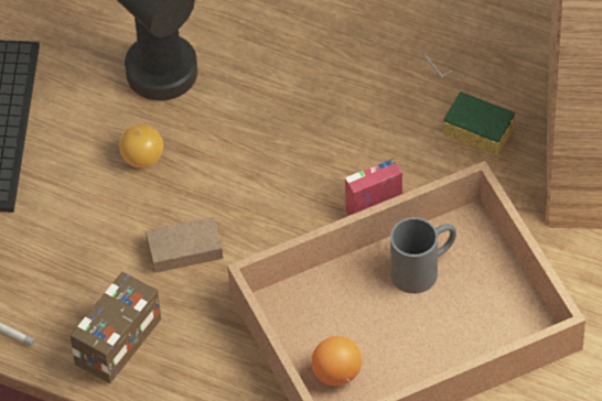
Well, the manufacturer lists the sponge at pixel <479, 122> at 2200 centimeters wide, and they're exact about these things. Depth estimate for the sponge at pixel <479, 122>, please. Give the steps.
2200 centimeters can't be right, so I'll go by the picture.
True size: about 6.6 cm
Edge pixels: (470, 143), (487, 101)
Size in the image = sqrt((487 - 470)^2 + (143 - 101)^2) = 45 px
Focal length: about 3170 px
Distance from the camera = focal length * true size / size in the image = 3170 * 6.6 / 45 = 464.9 cm
